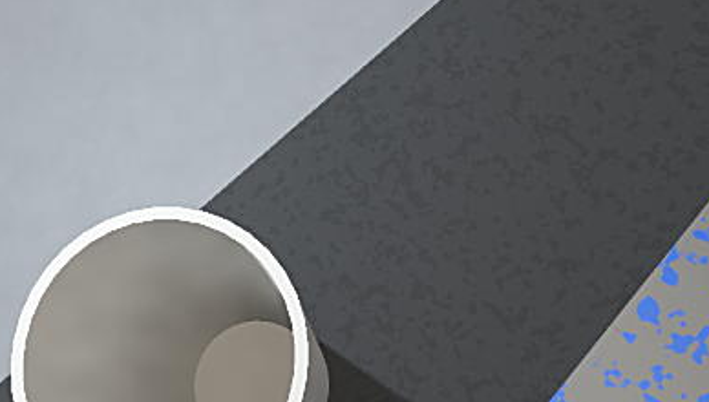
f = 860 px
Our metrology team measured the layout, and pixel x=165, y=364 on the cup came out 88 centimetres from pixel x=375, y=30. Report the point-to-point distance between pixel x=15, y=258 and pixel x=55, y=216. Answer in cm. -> 7.7 cm
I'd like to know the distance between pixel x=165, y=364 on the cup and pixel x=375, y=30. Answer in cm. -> 88 cm
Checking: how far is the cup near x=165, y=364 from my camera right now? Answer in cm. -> 32 cm
